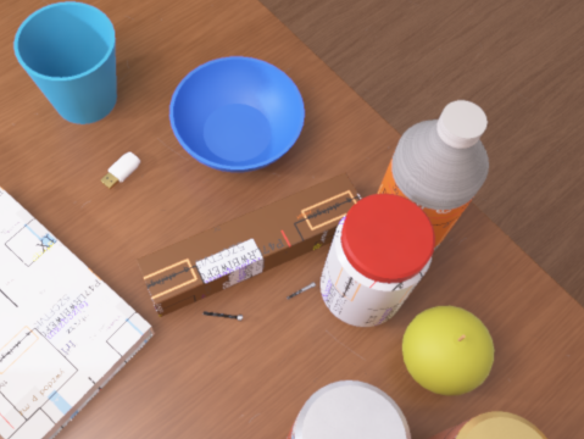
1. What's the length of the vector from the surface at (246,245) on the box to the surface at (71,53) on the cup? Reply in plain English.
The straight-line distance between the surface at (246,245) on the box and the surface at (71,53) on the cup is 26.4 centimeters.
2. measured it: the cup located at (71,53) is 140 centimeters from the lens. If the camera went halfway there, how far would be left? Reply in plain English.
That would be 70 centimeters.
